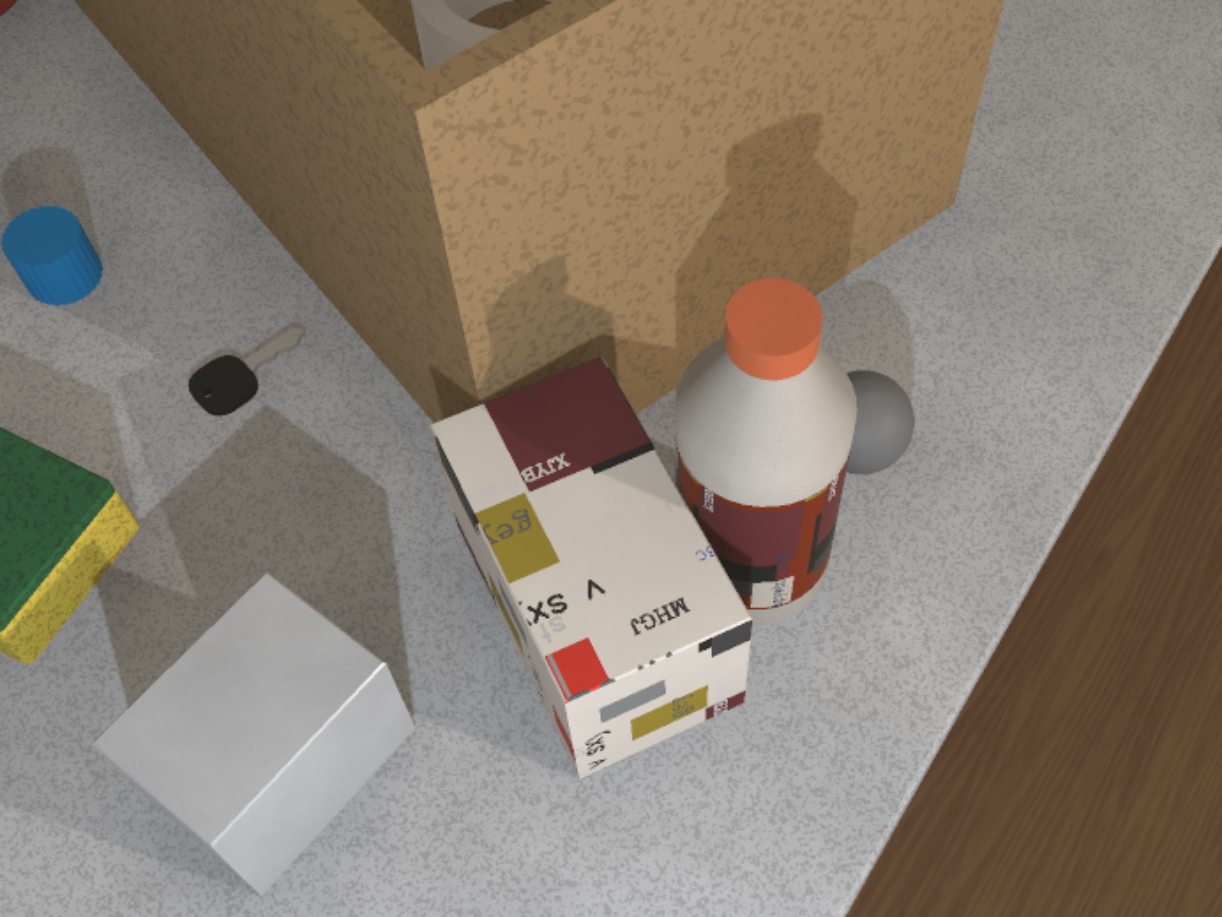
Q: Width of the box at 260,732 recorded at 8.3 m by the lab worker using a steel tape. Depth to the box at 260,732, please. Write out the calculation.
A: 8.3 m can't be right, so I'll go by the picture.
Physical size ≈ 8.3 cm
Edge pixels: (175, 821), (347, 633)
Size in pixels = √((347 − 175)² + (821 − 633)²) = 255 px
Focal length ≈ 1430 px
Depth = focal length × physical size ÷ size in pixels = 1430 × 8.3 ÷ 255 = 46.5 cm
